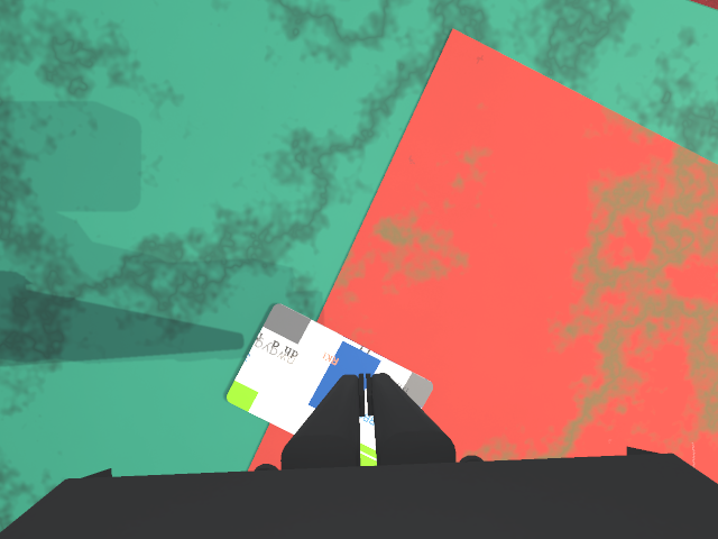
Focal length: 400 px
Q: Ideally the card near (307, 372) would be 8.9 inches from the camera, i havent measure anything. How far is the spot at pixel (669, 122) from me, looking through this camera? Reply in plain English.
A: Maybe 7.2 inches.
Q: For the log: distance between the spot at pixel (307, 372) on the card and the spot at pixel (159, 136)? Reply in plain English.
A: 5 inches or so.
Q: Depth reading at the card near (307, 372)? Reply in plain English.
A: 7.4 inches or so.
